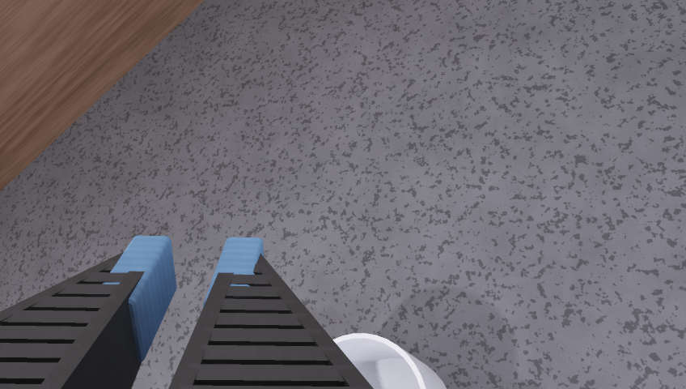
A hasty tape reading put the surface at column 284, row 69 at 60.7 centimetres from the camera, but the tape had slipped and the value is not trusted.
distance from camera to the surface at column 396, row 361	38 centimetres.
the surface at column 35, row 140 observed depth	66 centimetres.
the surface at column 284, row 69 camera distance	56.9 centimetres.
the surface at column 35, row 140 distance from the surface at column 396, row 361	54.8 centimetres.
